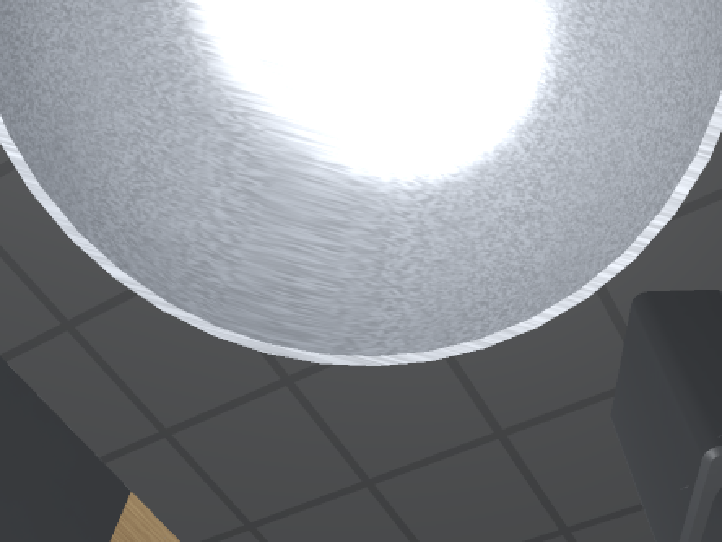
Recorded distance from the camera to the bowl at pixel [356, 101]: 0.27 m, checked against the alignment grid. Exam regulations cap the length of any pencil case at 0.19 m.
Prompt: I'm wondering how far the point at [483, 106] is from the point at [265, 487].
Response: 0.19 m

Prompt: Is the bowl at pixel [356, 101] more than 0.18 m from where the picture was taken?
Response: Yes

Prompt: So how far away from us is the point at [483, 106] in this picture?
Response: 0.27 m

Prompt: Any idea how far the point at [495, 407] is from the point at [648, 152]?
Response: 0.13 m

